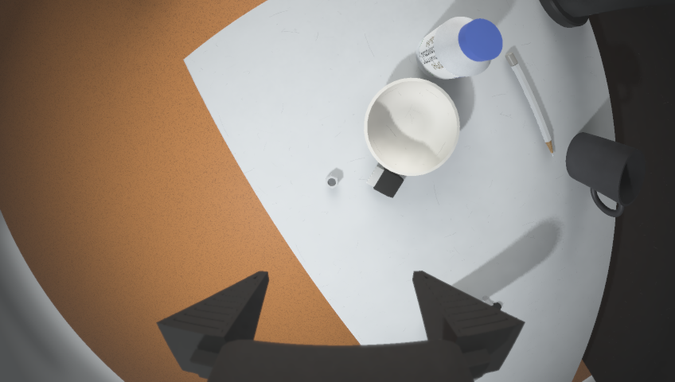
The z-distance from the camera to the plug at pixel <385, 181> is 277 mm.
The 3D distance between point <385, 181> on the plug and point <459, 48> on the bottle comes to 156 mm.
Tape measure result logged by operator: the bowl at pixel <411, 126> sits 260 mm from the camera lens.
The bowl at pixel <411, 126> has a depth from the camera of 260 mm.
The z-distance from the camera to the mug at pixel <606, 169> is 187 mm.
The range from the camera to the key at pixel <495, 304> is 342 mm.
